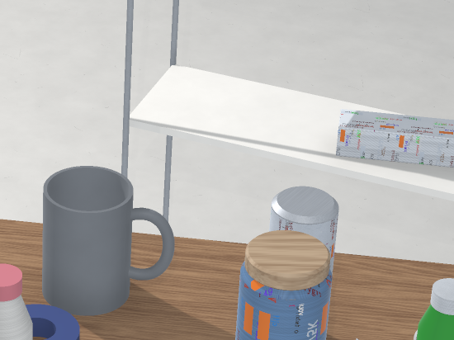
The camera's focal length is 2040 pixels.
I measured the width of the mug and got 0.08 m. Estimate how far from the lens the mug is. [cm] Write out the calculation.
True span: about 8.0 cm (your figure)
Endpoints: (43, 240), (174, 240)
Apparent span = 174 - 43 = 131 px
Distance = focal length * true span / apparent span = 2040 * 8.0 / 131 = 124.6 cm
